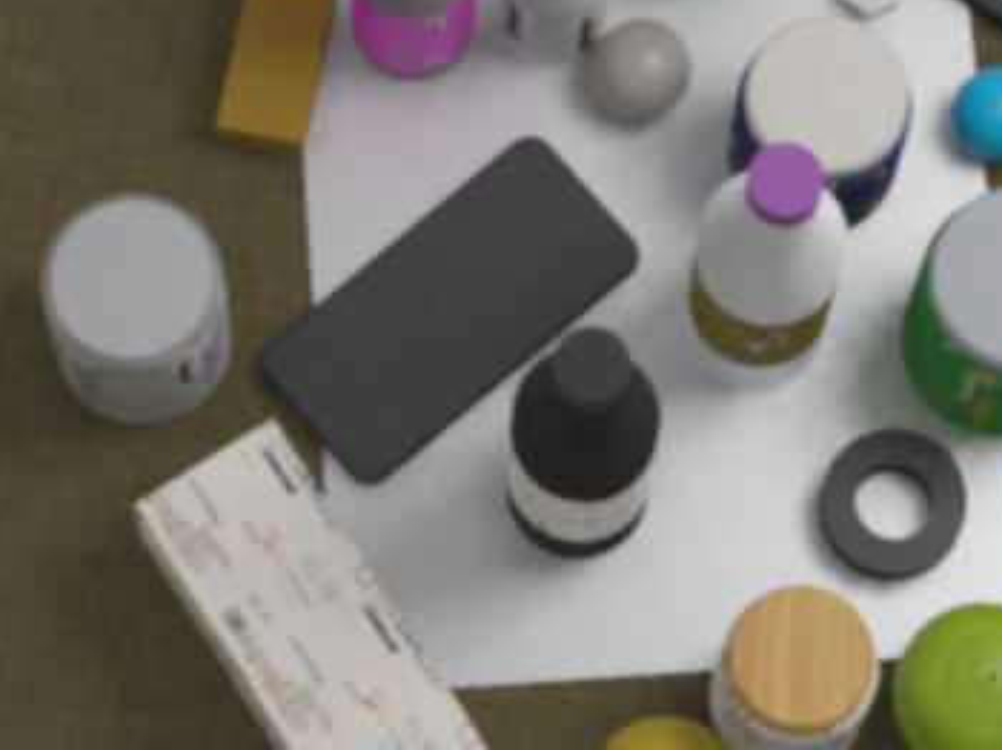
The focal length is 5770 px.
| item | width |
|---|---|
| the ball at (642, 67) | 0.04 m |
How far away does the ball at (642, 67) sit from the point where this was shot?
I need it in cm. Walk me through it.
True span = 4.0 cm, as given
Edges: (594, 68), (691, 68)
Span in pixels = 691 − 594 = 97 px
Distance = focal length × true span / span in pixels = 5770 × 4.0 / 97 = 237.9 cm
